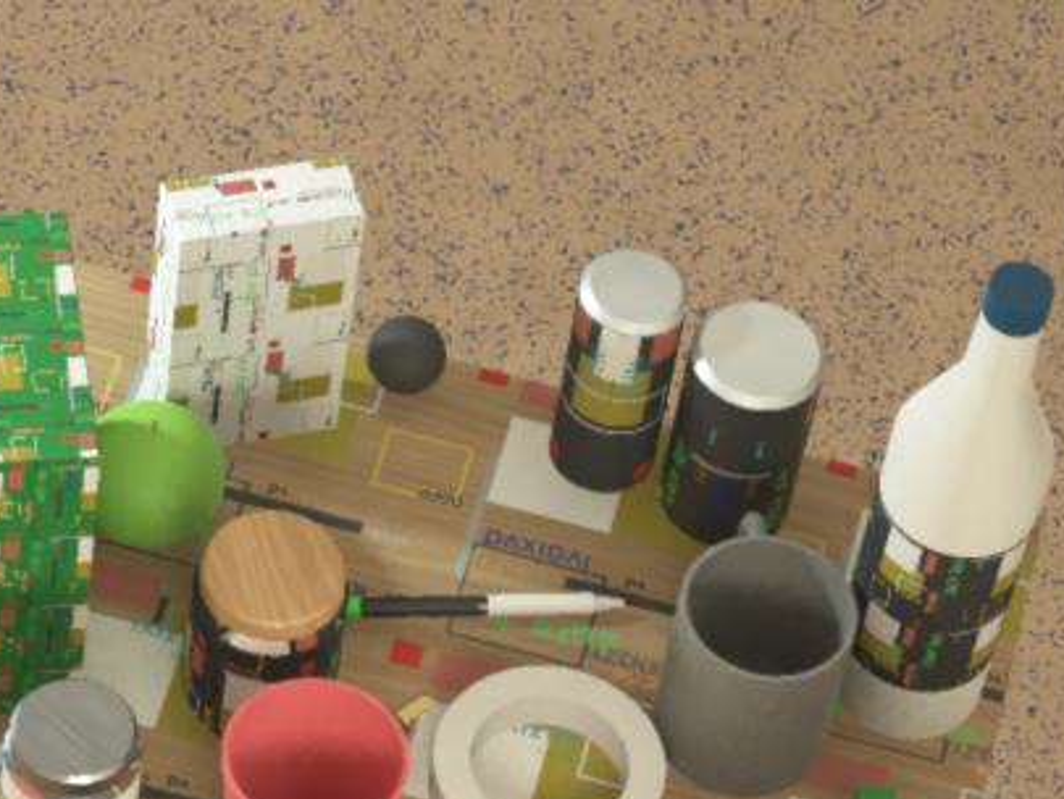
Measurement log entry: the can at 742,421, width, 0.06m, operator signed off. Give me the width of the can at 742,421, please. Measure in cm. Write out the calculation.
Actual span = 6.0 cm (given)
There's nothing to calculate: the width is 6.0 cm.
